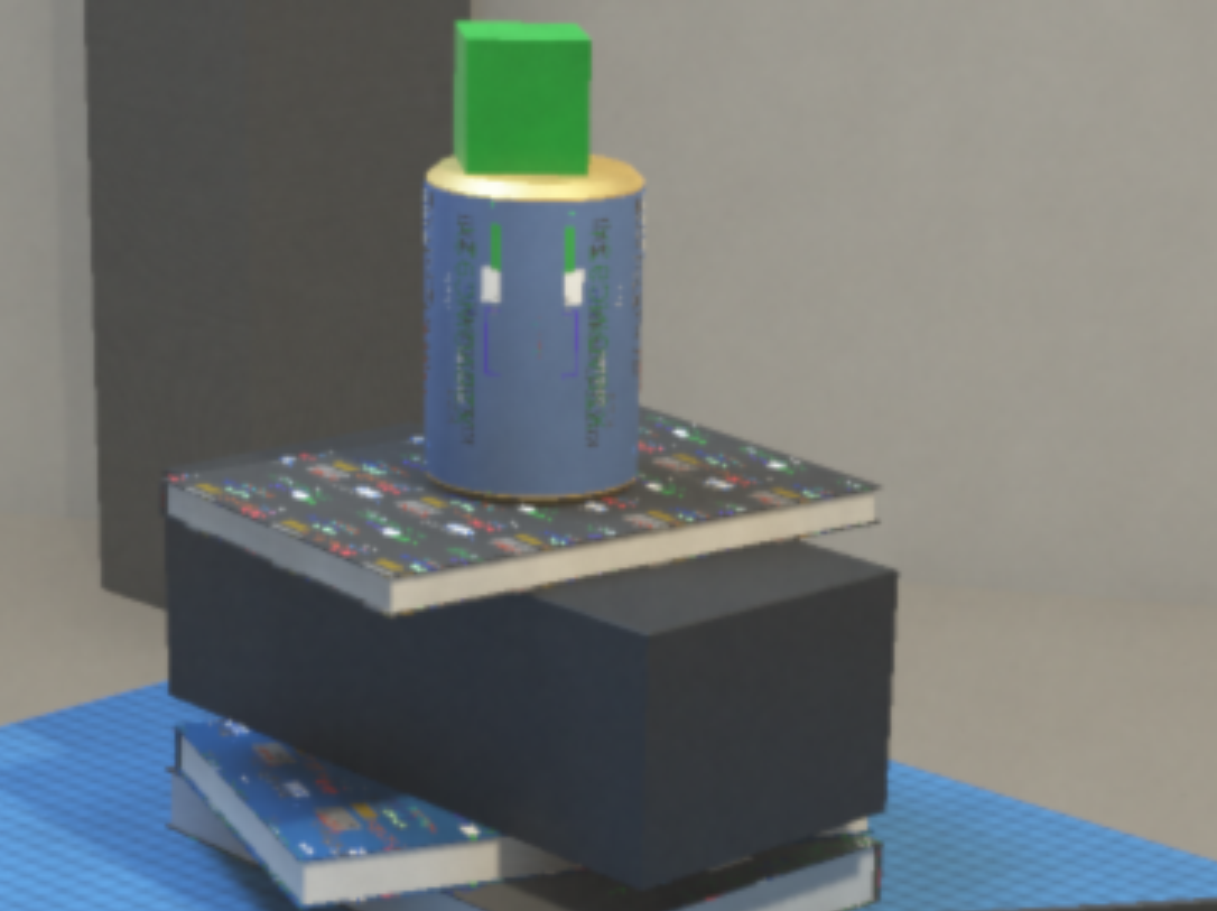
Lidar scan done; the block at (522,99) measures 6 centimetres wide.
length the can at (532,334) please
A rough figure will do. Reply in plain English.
It's 15 centimetres long.

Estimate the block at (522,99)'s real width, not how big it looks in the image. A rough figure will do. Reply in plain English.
6 centimetres, going by the figure you gave.

